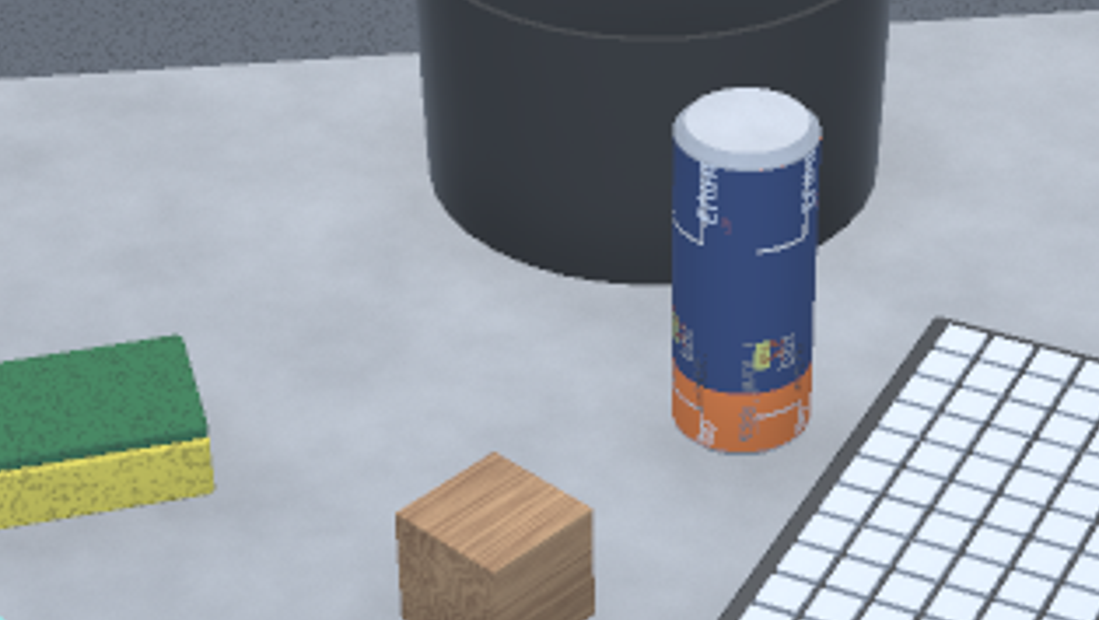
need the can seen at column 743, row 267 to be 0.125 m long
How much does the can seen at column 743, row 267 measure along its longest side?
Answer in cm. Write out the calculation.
Depth ≈ 115.4 cm
Opposite edges: (747, 89), (747, 453)
Size in the image = 453 - 89 = 364 px
Focal length ≈ 3120 px
True size = depth × size in the image / focal length = 115.4 × 364 / 3120 = 13.5 cm
